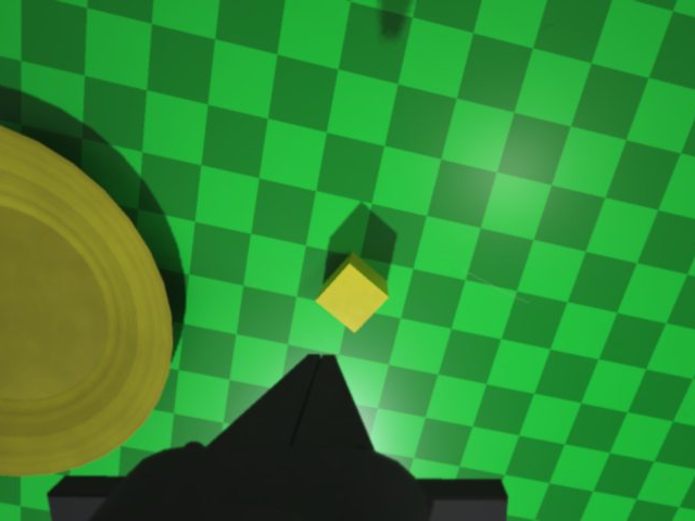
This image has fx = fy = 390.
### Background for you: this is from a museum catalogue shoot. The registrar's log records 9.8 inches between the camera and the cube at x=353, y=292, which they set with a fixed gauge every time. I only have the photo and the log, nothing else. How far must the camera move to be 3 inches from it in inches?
It works out to 6.8 inches.

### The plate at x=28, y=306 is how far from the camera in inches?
Depth: 11.8 inches.

